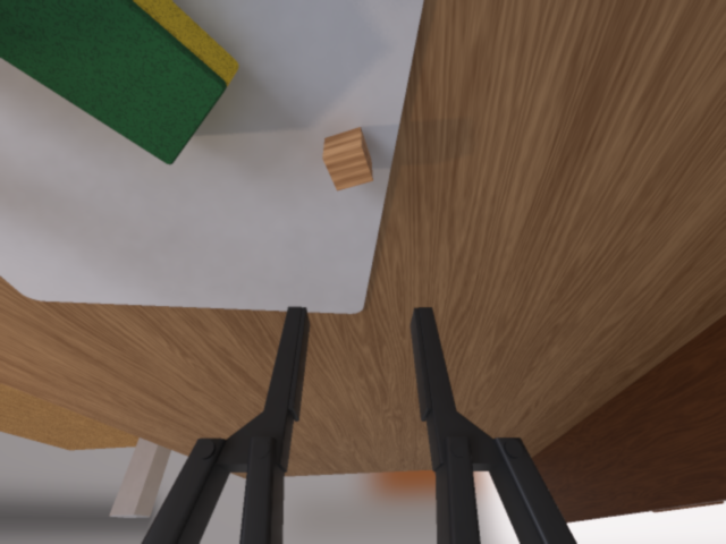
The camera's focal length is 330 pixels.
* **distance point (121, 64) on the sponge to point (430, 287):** 291 mm
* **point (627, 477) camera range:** 608 mm
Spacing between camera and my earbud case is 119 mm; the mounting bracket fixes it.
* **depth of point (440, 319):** 396 mm
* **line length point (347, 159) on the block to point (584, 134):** 162 mm
